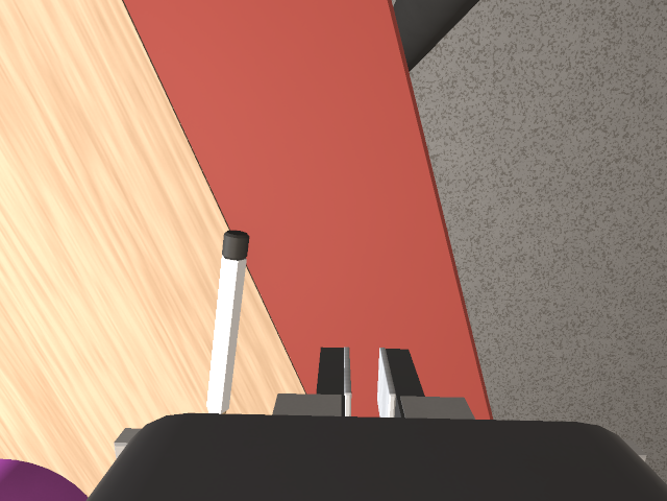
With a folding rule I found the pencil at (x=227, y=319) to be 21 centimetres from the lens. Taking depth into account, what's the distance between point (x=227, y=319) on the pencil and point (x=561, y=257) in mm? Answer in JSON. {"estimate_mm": 1273}
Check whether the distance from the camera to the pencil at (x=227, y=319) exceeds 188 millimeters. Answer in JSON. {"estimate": true}
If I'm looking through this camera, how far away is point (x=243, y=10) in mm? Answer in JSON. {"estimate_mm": 186}
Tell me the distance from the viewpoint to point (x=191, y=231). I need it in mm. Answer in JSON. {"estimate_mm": 211}
